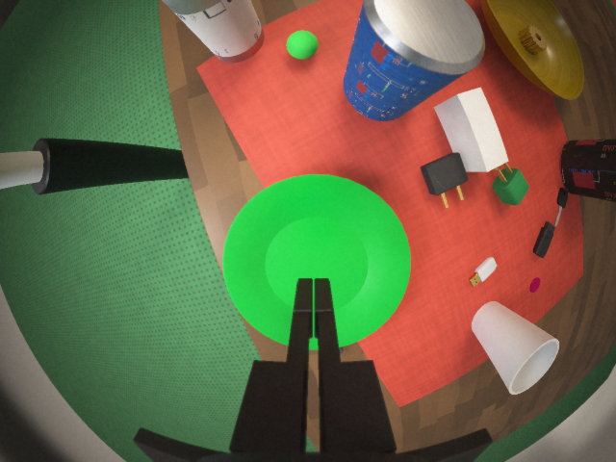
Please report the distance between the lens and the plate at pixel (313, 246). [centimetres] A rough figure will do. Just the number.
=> 22
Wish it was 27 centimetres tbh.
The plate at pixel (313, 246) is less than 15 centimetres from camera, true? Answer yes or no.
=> no
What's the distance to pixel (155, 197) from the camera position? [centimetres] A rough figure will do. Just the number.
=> 93
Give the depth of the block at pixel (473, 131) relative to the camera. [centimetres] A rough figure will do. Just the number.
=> 15
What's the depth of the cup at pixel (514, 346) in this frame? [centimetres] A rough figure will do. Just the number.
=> 15
